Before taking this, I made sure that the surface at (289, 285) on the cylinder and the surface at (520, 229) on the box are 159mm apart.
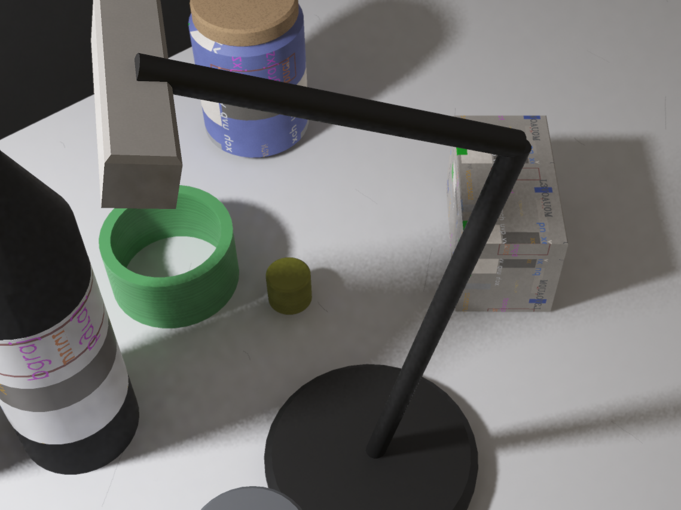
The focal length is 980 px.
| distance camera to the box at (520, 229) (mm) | 633 |
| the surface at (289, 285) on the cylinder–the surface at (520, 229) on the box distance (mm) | 159 |
